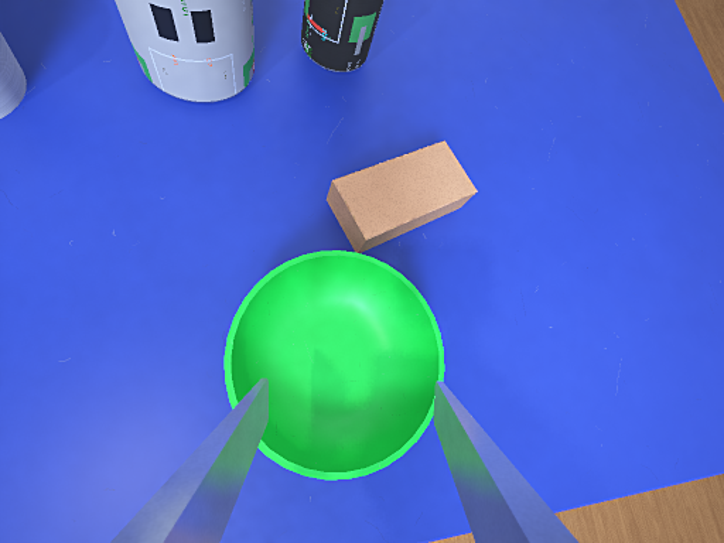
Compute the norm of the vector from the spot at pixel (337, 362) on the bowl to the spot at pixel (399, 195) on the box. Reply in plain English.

The spot at pixel (337, 362) on the bowl and the spot at pixel (399, 195) on the box are 10.9 centimetres apart.

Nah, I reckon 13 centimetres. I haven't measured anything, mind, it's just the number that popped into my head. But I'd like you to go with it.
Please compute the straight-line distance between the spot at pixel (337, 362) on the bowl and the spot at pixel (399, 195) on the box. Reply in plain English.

The distance from the spot at pixel (337, 362) on the bowl to the spot at pixel (399, 195) on the box is 10.9 centimetres.

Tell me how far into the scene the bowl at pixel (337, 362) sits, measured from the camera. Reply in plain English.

The bowl at pixel (337, 362) has a depth from the camera of 20.8 centimetres.

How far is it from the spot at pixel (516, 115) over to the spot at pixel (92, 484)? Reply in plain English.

The vector from the spot at pixel (516, 115) to the spot at pixel (92, 484) has a length of 38.2 centimetres.

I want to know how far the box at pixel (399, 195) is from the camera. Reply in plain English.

Along the camera's viewing axis, the box at pixel (399, 195) is 22.8 centimetres out.

